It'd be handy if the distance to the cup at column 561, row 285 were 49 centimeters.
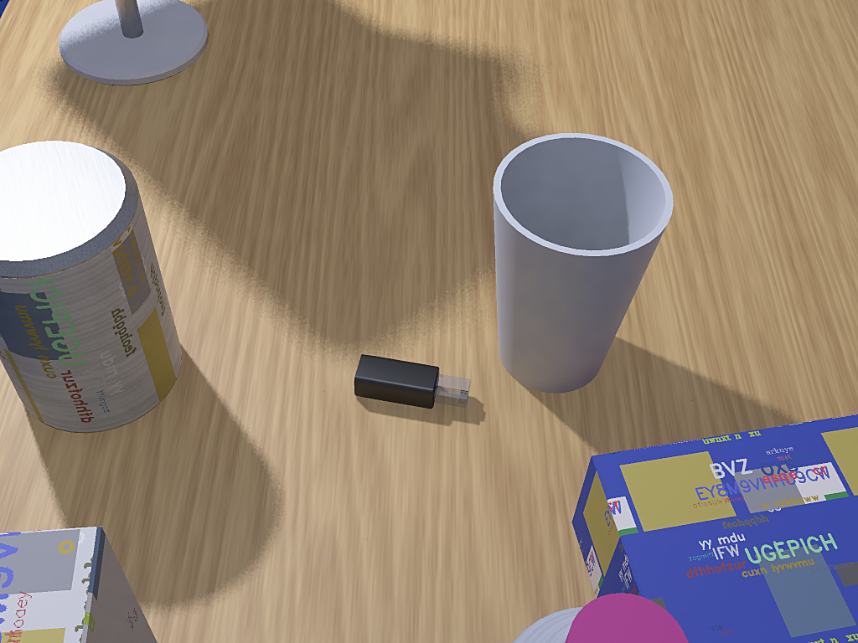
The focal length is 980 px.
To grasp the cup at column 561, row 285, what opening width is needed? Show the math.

Distance ≈ 39.6 cm
Endpoints: (494, 227), (635, 293)
Span in the image = sqrt((635 - 494)^2 + (293 - 227)^2) = 156 px
Actual span = distance * span in the image / focal length = 39.6 * 156 / 980 = 6.3 cm
